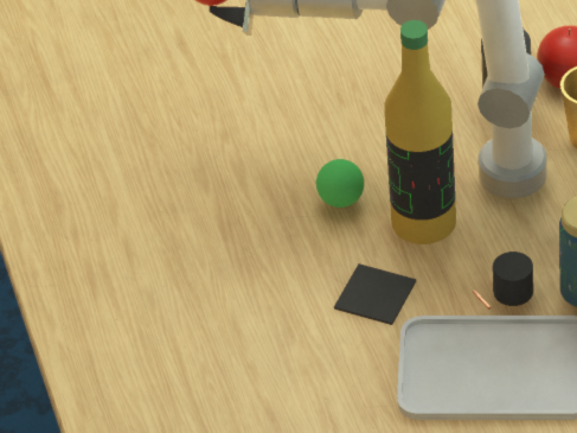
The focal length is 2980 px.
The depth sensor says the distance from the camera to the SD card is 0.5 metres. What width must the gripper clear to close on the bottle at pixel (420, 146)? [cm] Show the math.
Distance from the camera ≈ 335.4 cm
Edges: (386, 134), (452, 130)
Size in pixels = √((452 - 386)² + (134 - 130)²) = 66 px
Actual size = distance from the camera × size in pixels / focal length = 335.4 × 66 / 2980 = 7.4 cm
